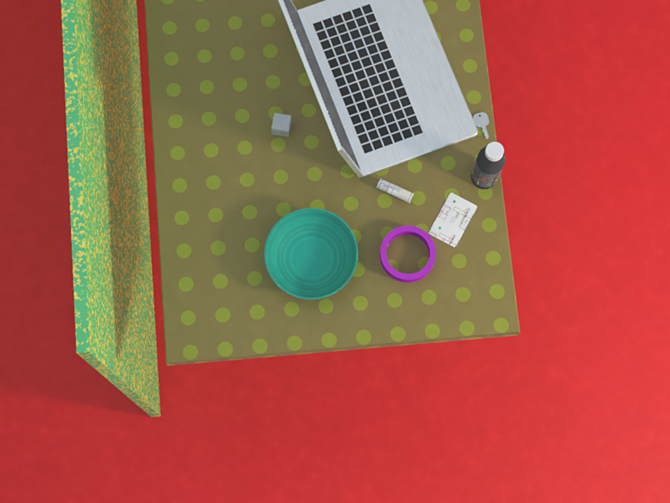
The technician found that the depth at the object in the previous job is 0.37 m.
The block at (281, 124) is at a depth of 2.32 m.
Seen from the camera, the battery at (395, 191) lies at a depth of 2.31 m.
